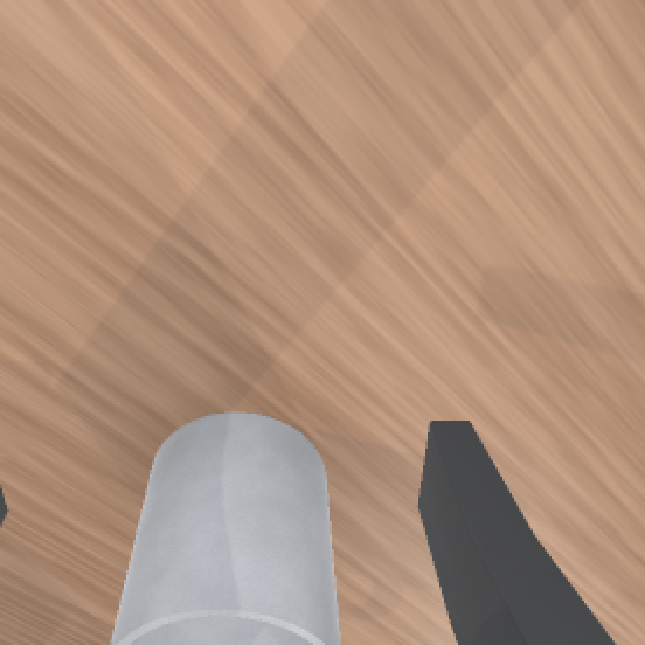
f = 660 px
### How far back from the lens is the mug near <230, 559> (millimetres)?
200

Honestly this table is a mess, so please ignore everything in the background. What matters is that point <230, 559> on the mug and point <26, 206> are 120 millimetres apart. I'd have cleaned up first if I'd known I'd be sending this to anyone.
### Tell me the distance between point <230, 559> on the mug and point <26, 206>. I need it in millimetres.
120

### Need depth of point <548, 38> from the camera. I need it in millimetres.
180

